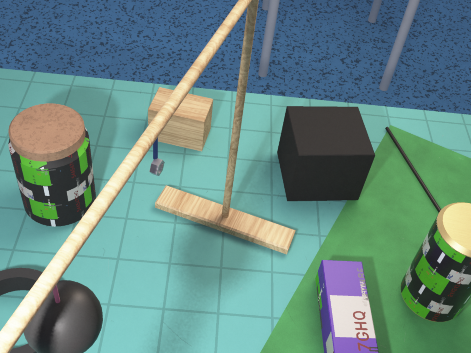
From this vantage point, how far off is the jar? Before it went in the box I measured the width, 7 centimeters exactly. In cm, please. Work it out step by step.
Real size = 7.0 cm (your figure)
Edge pixels: (15, 174), (90, 155)
Apparent size = √((90 − 15)² + (174 − 155)²) = 77 px
Focal length ≈ 600 px
Distance from the camera = focal length × real size / apparent size = 600 × 7.0 / 77 = 54.5 cm
